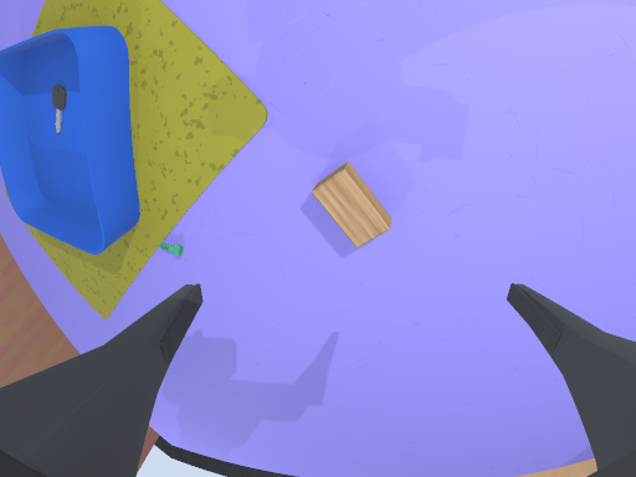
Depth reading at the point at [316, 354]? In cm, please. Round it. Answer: 31 cm or so.
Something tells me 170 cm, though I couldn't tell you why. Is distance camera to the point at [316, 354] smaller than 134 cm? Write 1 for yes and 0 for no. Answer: 1
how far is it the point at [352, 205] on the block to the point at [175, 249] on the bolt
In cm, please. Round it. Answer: It comes to 17 cm.
